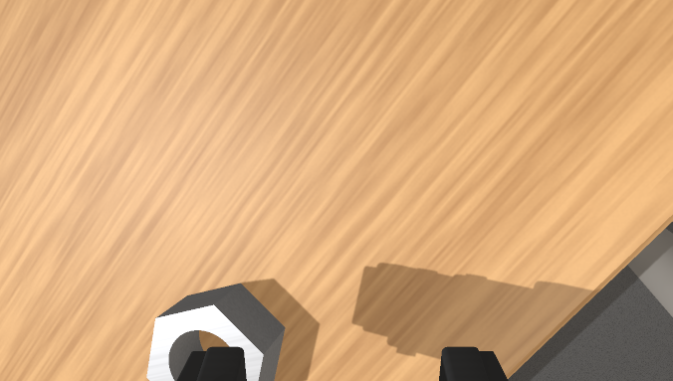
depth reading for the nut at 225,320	144 millimetres.
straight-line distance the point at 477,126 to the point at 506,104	9 millimetres.
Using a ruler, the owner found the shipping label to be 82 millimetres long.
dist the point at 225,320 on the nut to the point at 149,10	88 millimetres.
